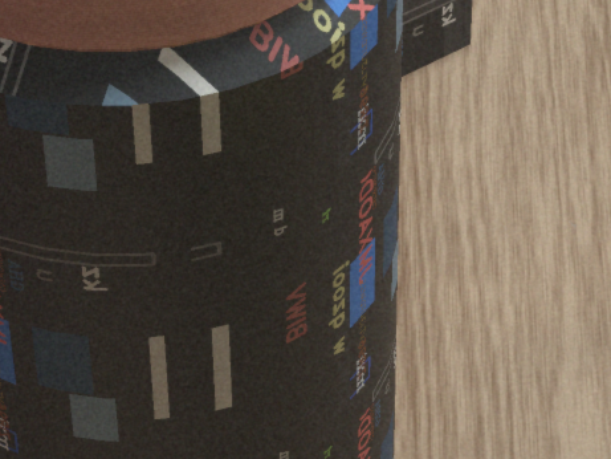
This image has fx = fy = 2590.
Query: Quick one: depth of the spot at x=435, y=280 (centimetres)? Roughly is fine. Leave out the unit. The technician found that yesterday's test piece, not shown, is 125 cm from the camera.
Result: 52
